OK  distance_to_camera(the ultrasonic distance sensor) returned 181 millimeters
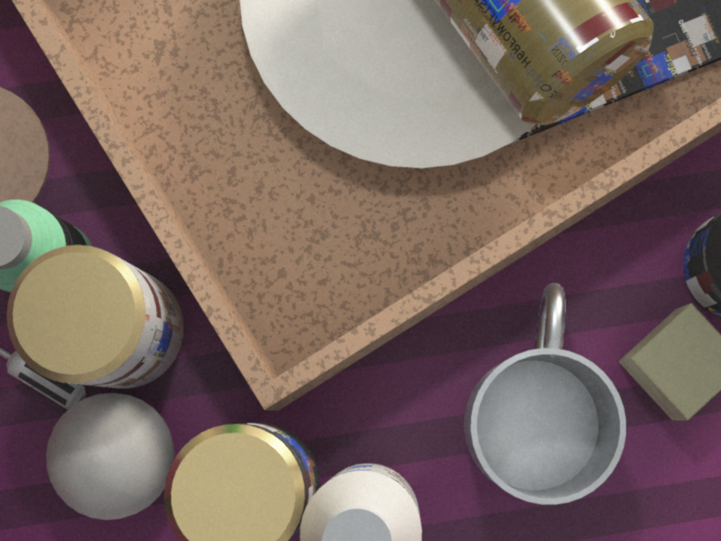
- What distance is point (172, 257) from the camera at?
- 694 millimeters
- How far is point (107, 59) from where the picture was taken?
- 780 millimeters
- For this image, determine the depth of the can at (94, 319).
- 644 millimeters
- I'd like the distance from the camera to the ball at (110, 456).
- 693 millimeters
